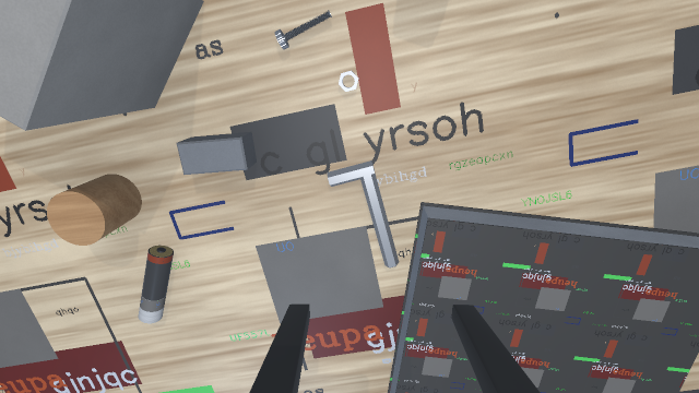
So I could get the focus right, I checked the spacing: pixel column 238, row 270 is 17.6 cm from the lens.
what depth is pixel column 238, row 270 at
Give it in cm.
17.6 cm from the camera.
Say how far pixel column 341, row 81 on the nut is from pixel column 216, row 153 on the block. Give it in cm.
5.5 cm
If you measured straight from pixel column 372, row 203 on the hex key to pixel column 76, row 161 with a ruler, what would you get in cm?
I get 12.8 cm.
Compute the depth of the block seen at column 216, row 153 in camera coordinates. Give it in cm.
14.4 cm from the camera.
